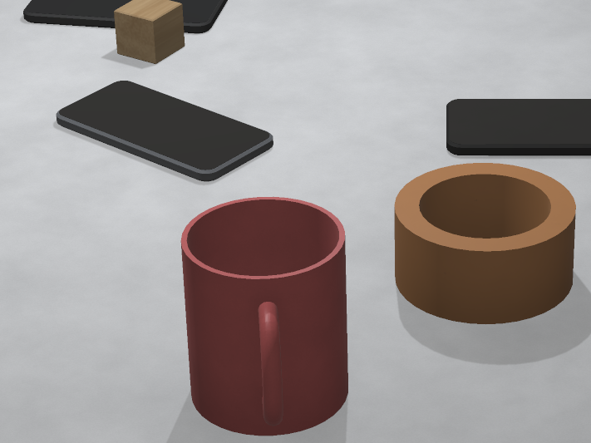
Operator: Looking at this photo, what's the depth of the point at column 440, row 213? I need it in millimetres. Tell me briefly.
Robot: Estimated at 1248 millimeters.
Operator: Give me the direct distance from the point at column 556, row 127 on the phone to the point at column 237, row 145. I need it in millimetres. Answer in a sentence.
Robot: It's about 210 millimeters.
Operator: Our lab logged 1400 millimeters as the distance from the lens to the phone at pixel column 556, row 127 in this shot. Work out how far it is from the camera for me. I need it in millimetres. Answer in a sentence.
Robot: It's 1400 millimeters away.
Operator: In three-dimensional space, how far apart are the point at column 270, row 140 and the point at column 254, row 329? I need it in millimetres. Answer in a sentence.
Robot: It comes to 332 millimeters.
